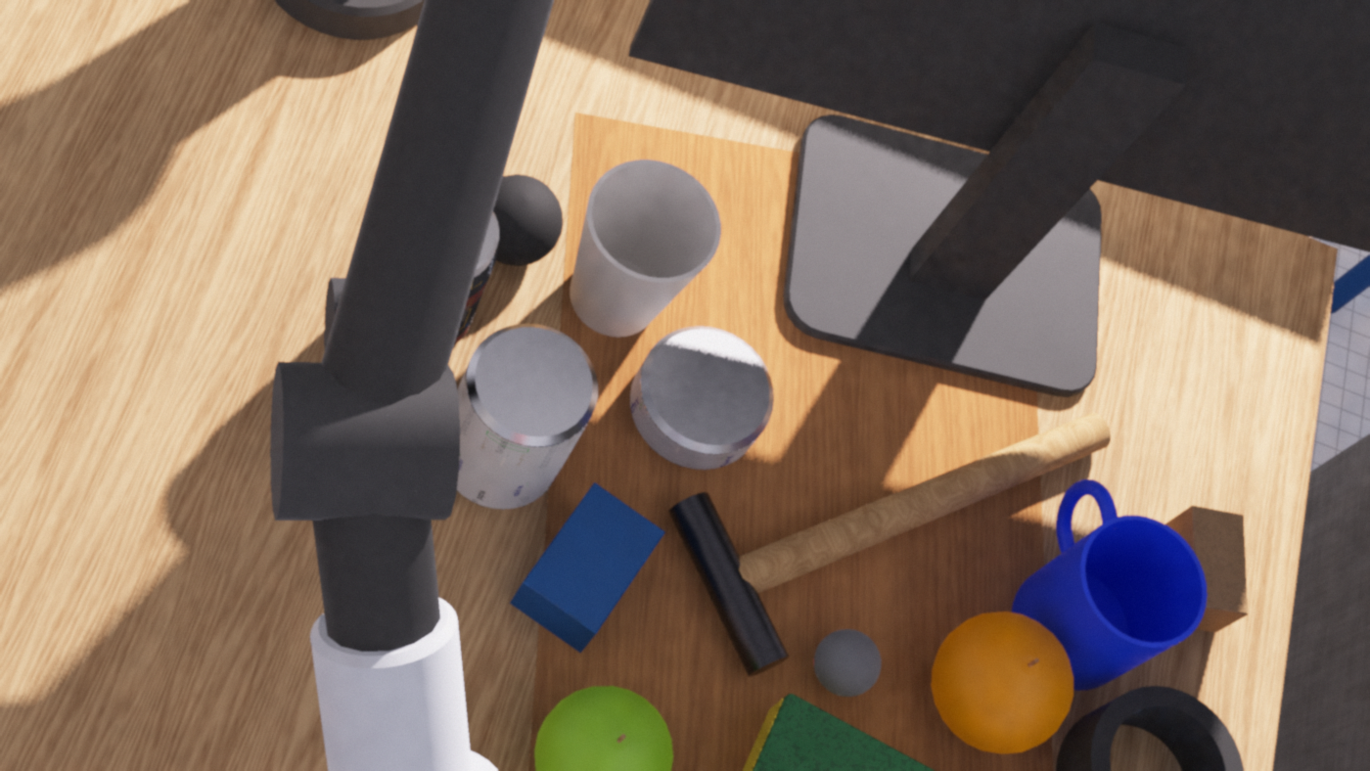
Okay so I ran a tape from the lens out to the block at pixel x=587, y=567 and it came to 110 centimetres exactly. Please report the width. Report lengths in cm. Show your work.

Distance from the camera ≈ 110.0 cm (your figure)
Endpoints: (551, 542), (623, 593)
Size in pixels = √((623 - 551)² + (593 - 542)²) = 88 px
Focal length ≈ 1940 px
Real size = distance from the camera × size in pixels / focal length = 110.0 × 88 / 1940 = 5.0 cm
